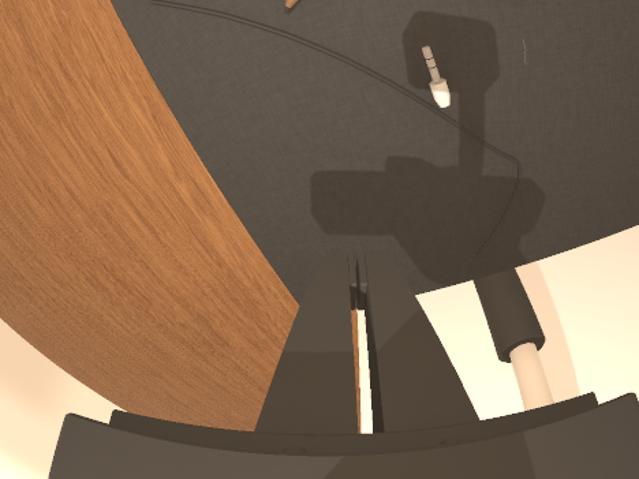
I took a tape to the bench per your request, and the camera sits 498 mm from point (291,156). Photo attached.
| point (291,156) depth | 498 mm. |
